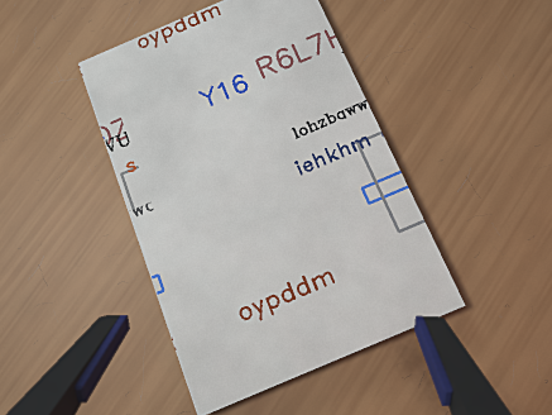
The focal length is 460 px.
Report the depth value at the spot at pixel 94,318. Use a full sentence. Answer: Seen from the camera, the spot at pixel 94,318 lies at a depth of 0.306 metres.
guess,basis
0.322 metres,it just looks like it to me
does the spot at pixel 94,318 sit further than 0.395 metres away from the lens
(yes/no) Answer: no
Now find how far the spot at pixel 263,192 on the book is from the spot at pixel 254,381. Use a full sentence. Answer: A string stretched from the spot at pixel 263,192 on the book to the spot at pixel 254,381 would measure 0.114 metres.
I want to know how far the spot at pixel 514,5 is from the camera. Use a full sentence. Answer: The scene depth at the spot at pixel 514,5 is 0.309 metres.
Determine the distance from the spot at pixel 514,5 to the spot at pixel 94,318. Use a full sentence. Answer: As the crow flies, the spot at pixel 514,5 to the spot at pixel 94,318 is 0.348 metres.
